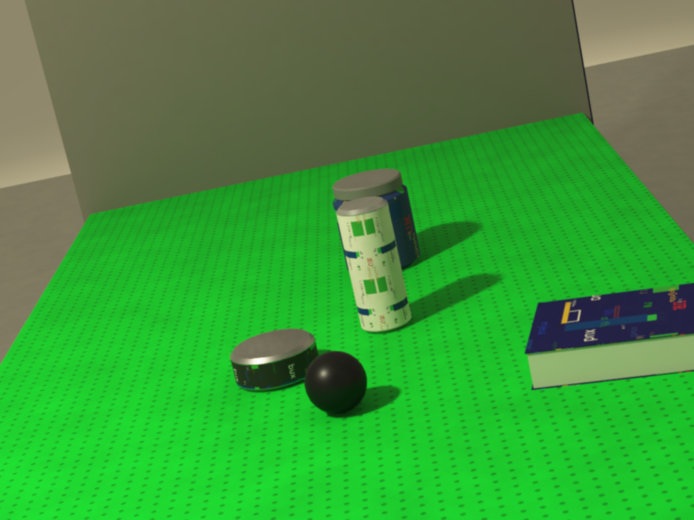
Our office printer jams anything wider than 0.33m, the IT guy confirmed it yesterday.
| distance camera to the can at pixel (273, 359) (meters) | 1.47 |
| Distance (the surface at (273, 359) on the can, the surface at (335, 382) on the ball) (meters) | 0.13 |
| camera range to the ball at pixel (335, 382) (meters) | 1.36 |
